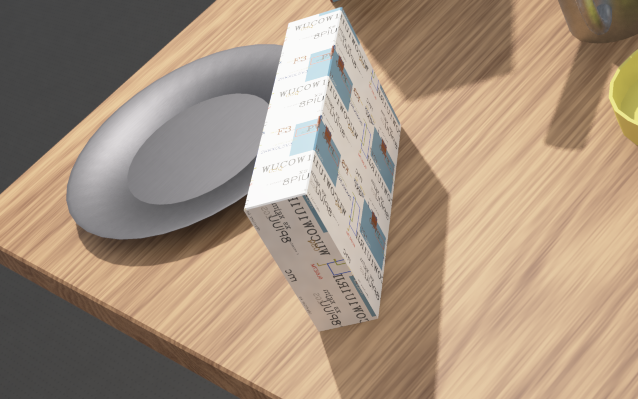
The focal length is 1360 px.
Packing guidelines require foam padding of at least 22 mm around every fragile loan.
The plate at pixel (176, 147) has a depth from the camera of 977 mm.
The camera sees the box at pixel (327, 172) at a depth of 737 mm.
